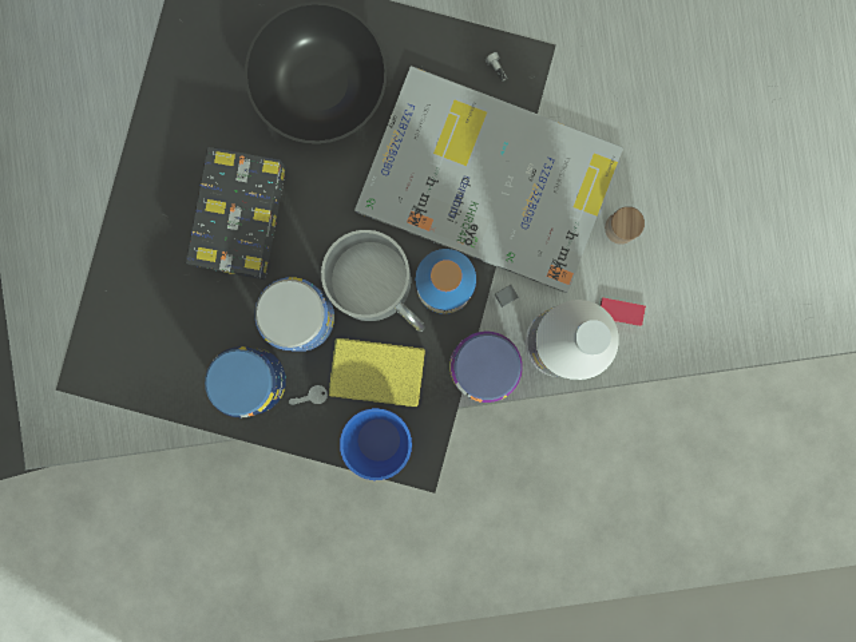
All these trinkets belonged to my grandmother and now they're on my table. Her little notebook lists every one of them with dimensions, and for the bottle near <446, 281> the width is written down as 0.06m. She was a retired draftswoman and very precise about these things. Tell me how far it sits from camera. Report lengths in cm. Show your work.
Actual size = 6.0 cm, as given
Endpoints: (423, 302), (467, 258)
Size in pixels = √((467 − 423)² + (302 − 258)²) = 62 px
Focal length ≈ 1320 px
Depth = focal length × actual size ÷ size in pixels = 1320 × 6.0 ÷ 62 = 127.7 cm
